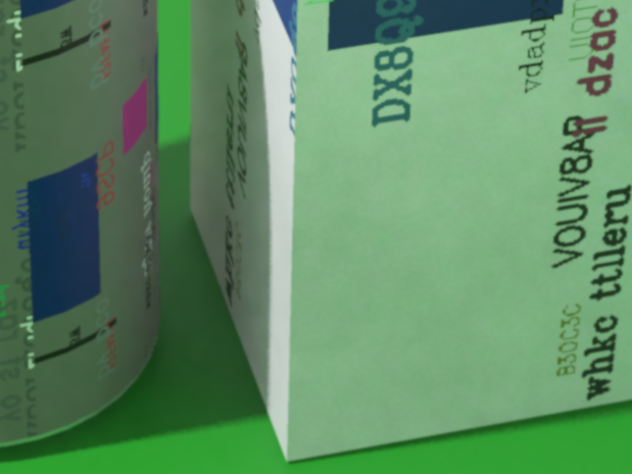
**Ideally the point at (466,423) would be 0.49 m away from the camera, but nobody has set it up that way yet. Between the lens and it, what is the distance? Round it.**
About 0.64 m from the camera.

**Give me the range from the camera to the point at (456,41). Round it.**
I'd estimate 0.58 m.

